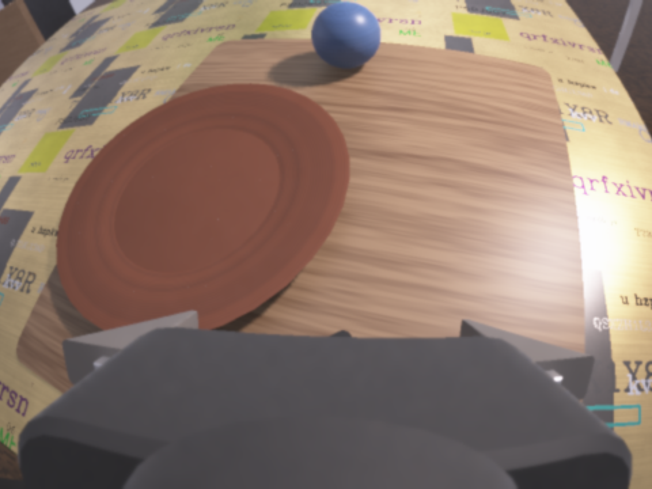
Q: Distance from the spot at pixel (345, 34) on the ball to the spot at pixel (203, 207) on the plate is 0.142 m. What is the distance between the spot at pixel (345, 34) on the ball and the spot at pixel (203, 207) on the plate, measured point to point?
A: 0.142 m.
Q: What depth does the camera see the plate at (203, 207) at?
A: 0.198 m.
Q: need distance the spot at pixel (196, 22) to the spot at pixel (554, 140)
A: 0.377 m.
